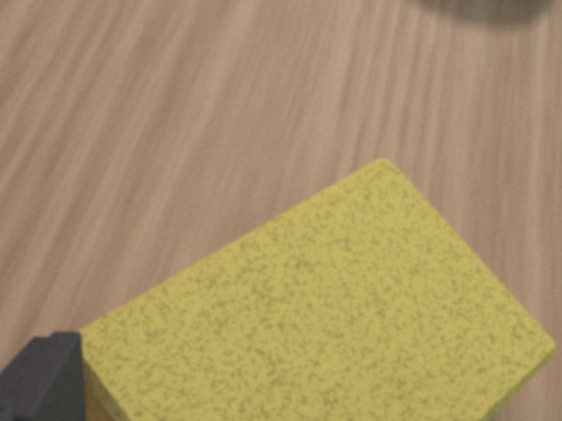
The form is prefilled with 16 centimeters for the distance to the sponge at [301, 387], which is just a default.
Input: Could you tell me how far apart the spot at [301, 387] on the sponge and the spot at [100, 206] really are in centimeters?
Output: 8.1 centimeters
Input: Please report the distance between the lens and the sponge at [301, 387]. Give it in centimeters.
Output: 18.7 centimeters
